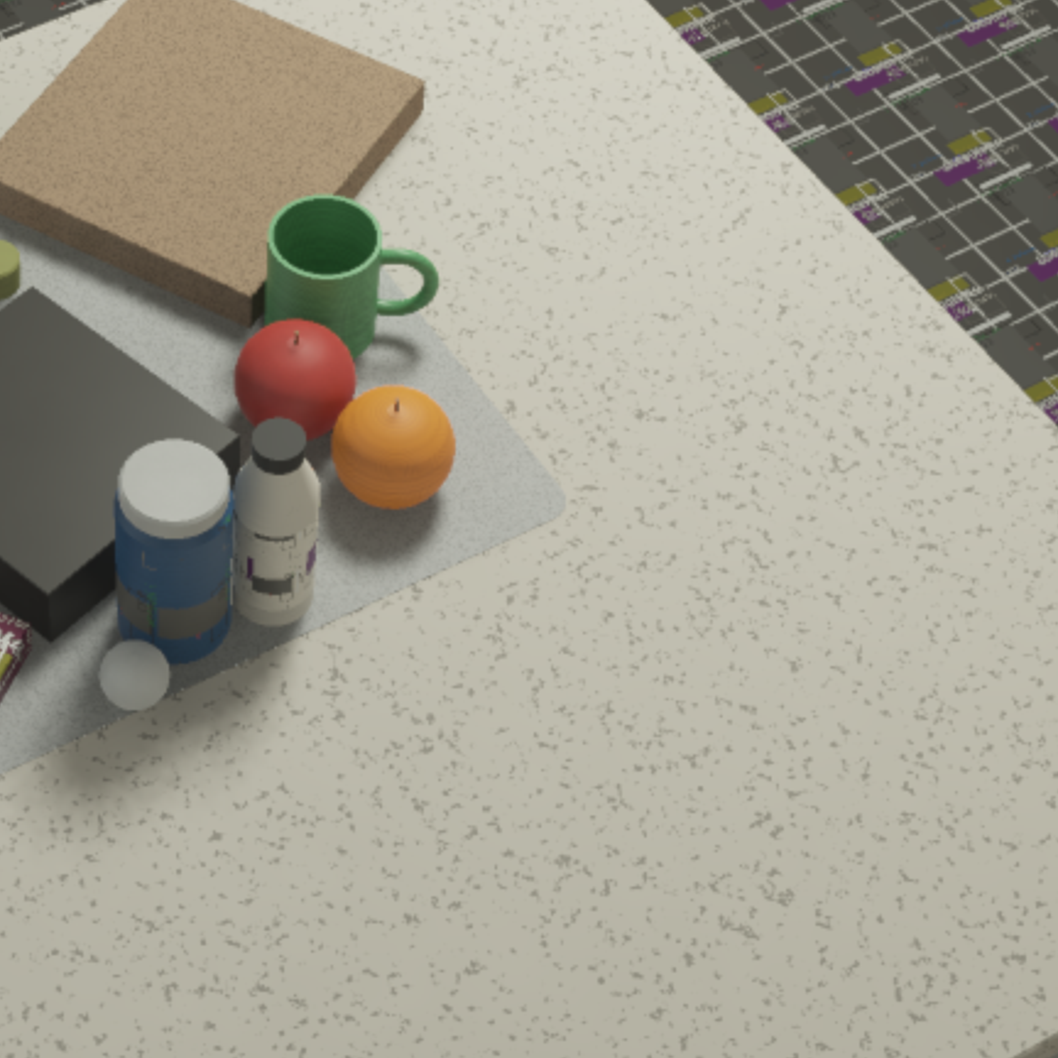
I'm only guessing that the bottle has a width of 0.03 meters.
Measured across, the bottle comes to 0.05 meters.
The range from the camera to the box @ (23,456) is 1.79 meters.
